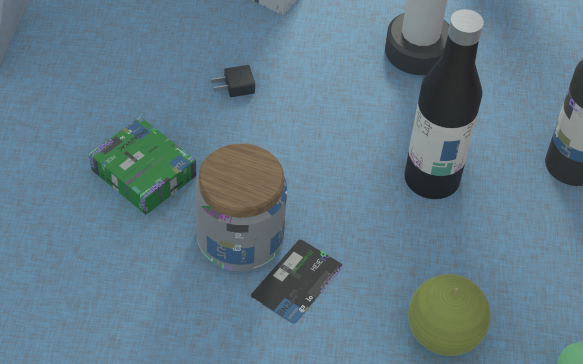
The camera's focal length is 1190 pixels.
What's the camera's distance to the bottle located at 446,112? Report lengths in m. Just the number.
1.143

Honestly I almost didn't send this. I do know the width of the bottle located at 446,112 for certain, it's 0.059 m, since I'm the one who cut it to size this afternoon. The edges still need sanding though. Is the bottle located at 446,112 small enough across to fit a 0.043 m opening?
no

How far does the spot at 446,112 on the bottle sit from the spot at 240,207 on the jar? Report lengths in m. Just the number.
0.221

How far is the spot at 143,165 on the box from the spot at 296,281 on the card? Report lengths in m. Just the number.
0.203

